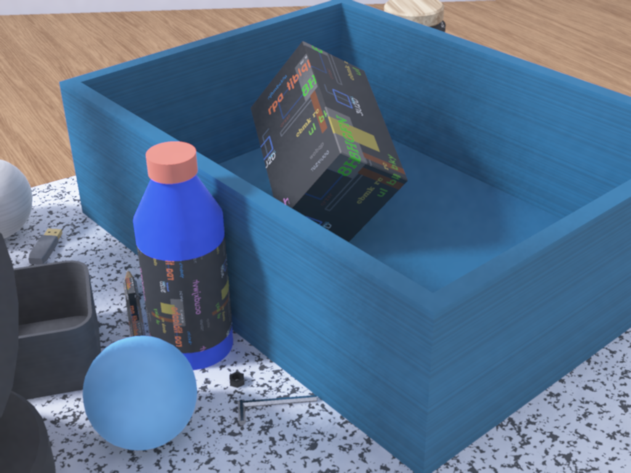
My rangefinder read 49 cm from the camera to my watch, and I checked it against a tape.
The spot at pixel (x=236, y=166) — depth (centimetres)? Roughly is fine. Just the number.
85

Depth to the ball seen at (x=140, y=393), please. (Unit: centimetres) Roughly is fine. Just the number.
51

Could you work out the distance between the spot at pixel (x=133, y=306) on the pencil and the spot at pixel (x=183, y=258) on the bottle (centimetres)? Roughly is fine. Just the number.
11

